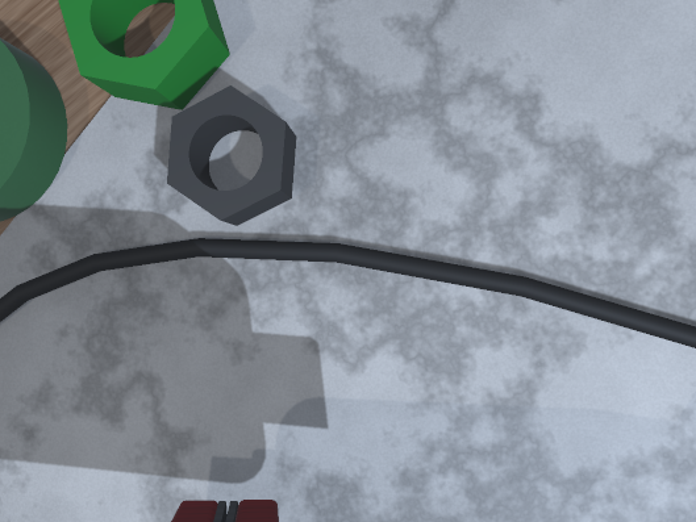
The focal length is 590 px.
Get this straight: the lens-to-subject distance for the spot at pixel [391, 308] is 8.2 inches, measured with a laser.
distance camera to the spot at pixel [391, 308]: 8.2 inches
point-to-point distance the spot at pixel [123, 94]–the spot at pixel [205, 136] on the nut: 1.4 inches
